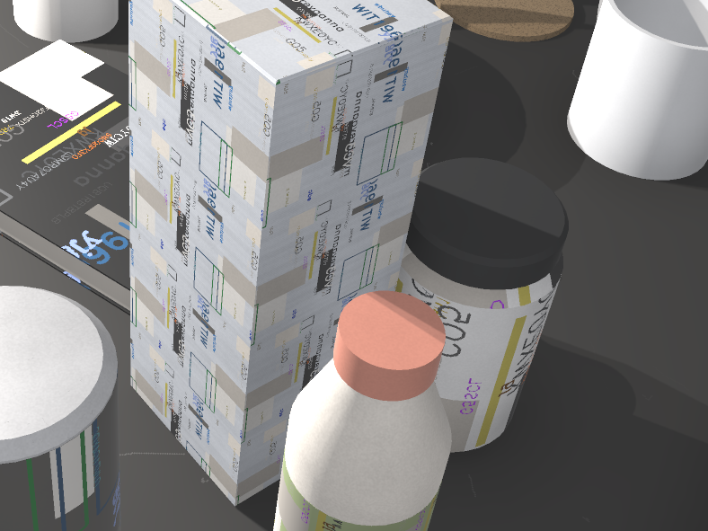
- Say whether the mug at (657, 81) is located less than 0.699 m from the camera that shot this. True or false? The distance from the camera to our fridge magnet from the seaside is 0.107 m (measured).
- True.
